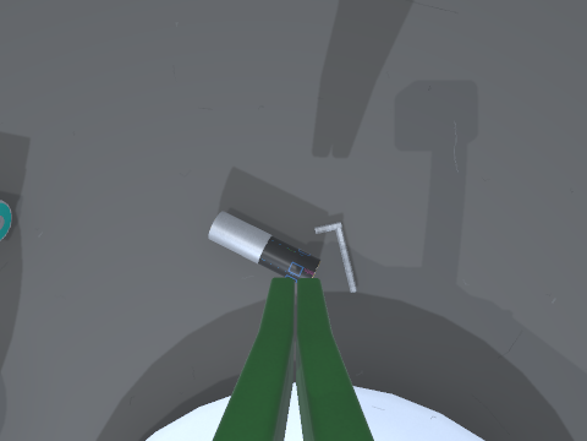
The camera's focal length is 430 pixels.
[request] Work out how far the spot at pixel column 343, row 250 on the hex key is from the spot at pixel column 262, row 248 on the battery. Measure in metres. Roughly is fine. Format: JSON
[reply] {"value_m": 0.04}
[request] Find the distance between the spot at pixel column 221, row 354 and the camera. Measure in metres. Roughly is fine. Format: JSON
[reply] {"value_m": 0.19}
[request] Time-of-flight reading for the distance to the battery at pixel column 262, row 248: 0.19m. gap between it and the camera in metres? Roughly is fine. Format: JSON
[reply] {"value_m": 0.19}
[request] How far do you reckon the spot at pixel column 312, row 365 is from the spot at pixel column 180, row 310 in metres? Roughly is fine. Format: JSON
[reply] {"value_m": 0.11}
